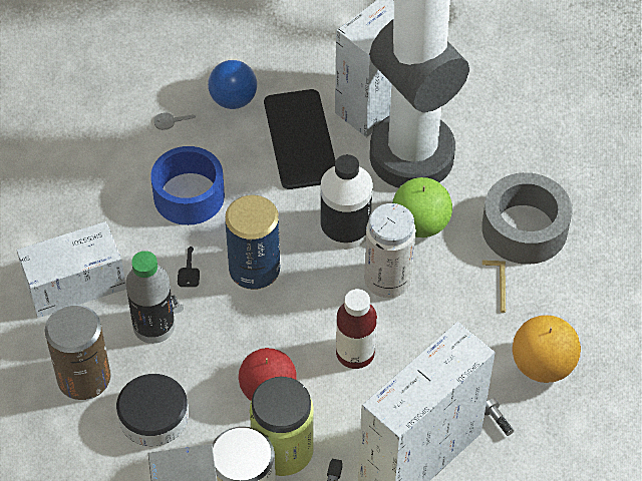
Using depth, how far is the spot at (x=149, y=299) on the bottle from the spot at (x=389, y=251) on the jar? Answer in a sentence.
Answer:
The distance from the spot at (x=149, y=299) on the bottle to the spot at (x=389, y=251) on the jar is 1 foot.
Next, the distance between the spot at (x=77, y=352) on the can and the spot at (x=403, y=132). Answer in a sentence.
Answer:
In the real scene, the spot at (x=77, y=352) on the can and the spot at (x=403, y=132) are separated by 1.7 feet, point to point.
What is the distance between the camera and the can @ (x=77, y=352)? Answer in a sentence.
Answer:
The can @ (x=77, y=352) has a depth from the camera of 6.4 feet.
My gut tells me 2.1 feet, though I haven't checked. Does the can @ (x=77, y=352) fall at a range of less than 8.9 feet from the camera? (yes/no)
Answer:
yes
